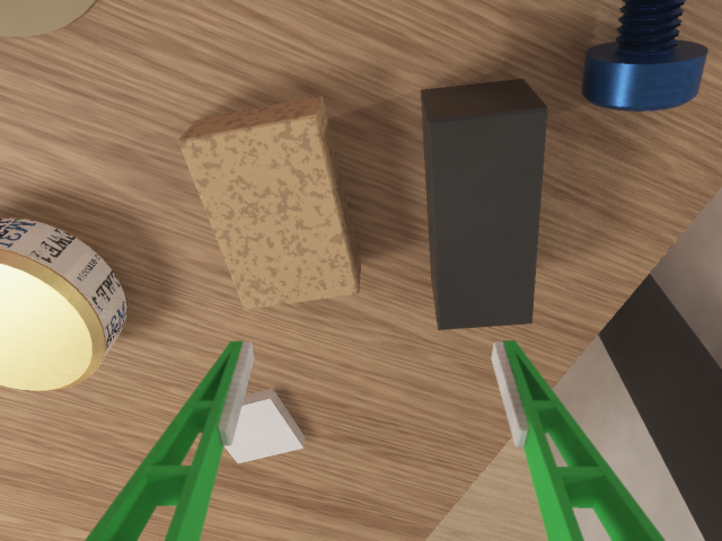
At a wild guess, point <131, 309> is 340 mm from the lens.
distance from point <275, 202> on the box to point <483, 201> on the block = 81 mm
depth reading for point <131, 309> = 282 mm
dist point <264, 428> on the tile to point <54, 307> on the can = 136 mm
